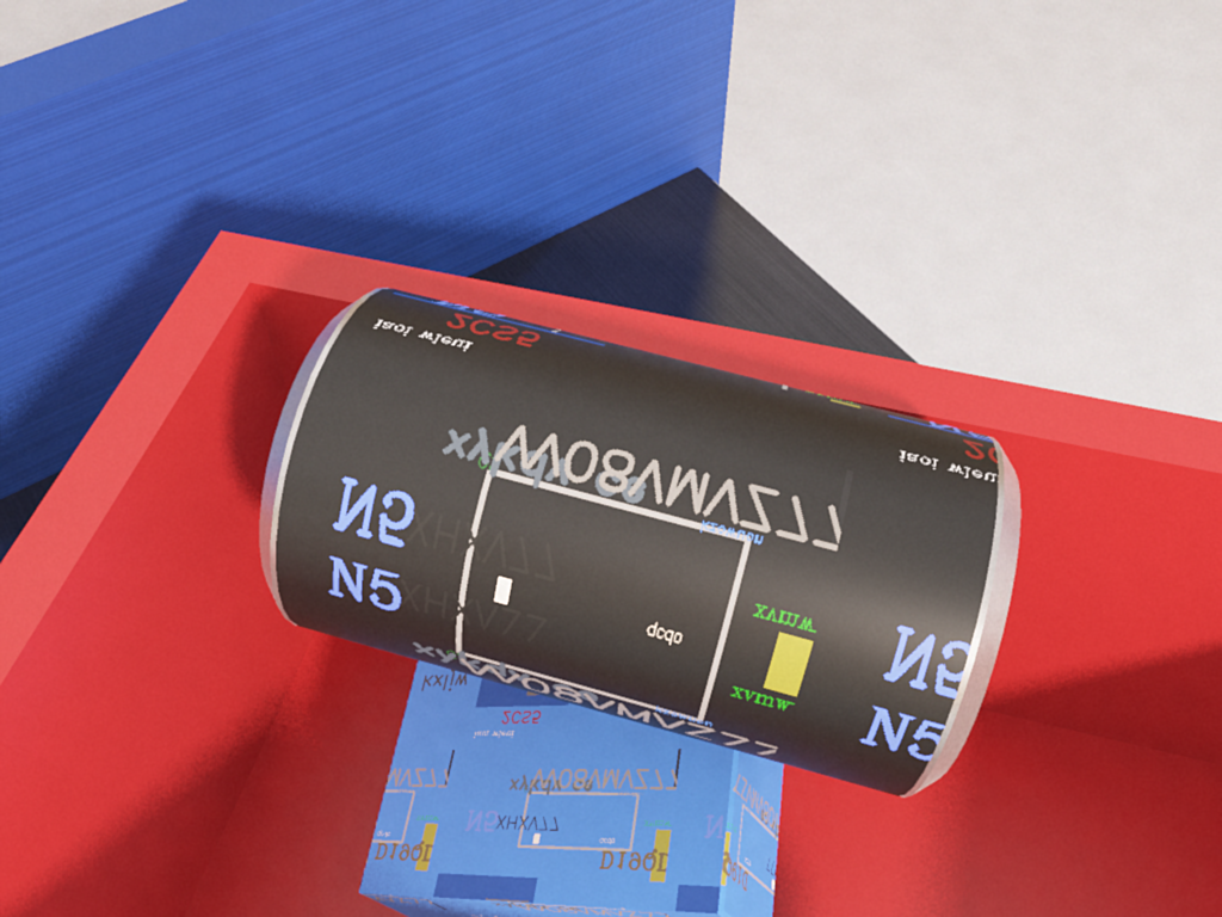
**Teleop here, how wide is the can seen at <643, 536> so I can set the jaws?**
2.5 inches

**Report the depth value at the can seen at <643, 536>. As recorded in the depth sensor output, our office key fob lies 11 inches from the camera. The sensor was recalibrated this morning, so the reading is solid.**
7.3 inches

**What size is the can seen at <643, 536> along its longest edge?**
4.8 inches

